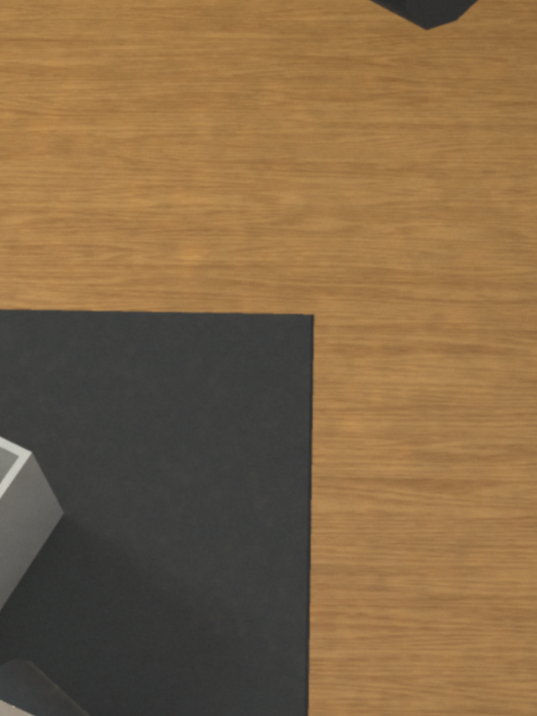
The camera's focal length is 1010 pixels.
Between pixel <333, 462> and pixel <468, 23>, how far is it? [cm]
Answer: roughly 104 centimetres
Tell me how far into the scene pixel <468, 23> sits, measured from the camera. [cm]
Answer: roughly 208.1 centimetres
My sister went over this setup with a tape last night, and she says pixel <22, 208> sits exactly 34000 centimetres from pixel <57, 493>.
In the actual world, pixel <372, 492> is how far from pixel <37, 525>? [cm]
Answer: roughly 108 centimetres
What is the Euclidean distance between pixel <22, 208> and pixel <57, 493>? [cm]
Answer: It looks closer to 139.7 centimetres, so I'd double-check that 34000 centimetres.
